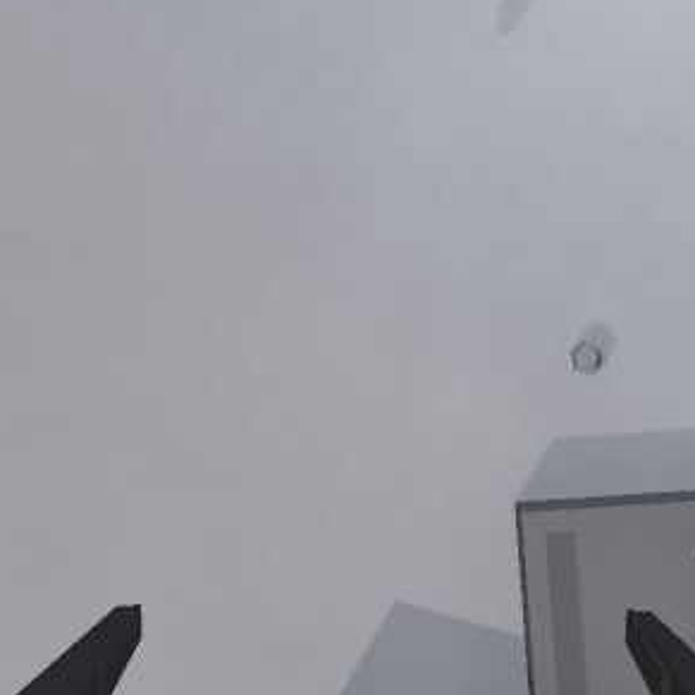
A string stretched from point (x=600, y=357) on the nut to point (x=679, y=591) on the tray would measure 7.6 centimetres.
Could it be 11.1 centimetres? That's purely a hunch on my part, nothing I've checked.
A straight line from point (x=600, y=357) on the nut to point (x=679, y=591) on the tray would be 7.6 centimetres long.
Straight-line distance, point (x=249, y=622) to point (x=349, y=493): 5.1 centimetres.
